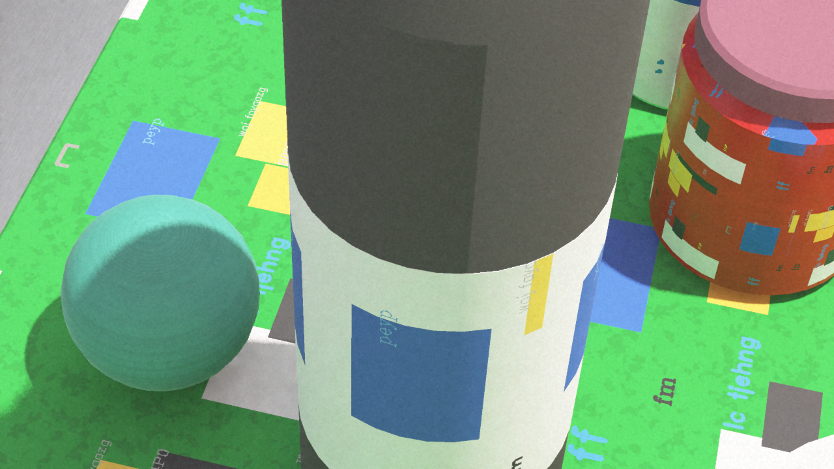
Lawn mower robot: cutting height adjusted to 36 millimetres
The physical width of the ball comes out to 65 millimetres.
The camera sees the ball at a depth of 511 millimetres.
